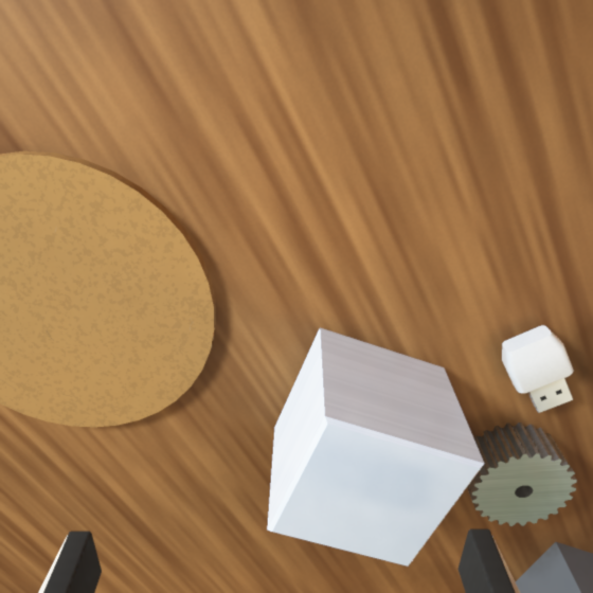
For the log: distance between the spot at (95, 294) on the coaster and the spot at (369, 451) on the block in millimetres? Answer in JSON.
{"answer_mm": 94}
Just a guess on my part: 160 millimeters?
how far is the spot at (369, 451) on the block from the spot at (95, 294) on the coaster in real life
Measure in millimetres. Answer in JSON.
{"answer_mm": 94}
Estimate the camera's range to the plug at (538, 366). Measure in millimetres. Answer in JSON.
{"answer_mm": 161}
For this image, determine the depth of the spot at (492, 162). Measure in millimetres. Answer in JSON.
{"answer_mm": 139}
